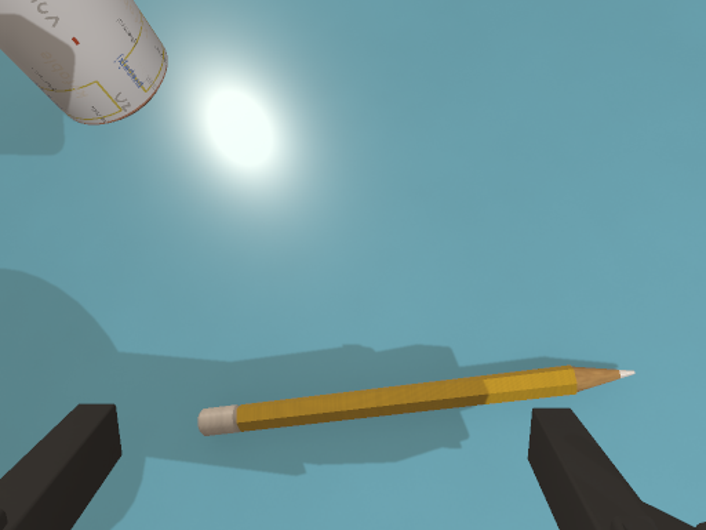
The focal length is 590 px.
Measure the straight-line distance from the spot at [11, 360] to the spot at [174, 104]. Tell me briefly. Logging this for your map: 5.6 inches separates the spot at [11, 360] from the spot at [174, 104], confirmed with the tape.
Straight line: 5.6 inches.
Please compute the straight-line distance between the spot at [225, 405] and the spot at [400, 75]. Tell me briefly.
6.5 inches
